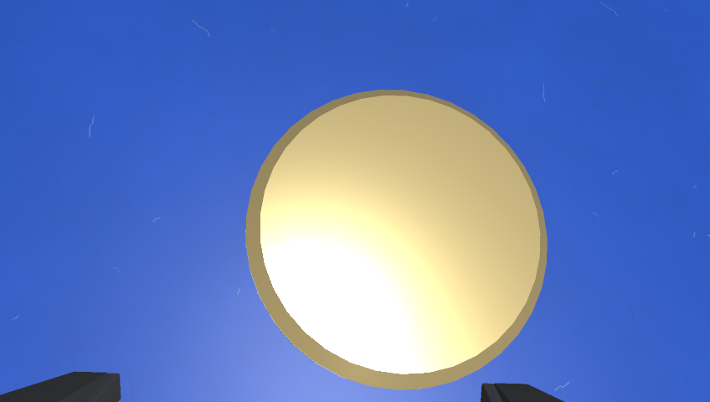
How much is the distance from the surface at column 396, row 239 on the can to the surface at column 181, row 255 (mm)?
72 mm
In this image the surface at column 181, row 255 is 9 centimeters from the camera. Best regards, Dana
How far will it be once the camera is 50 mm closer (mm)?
40 mm
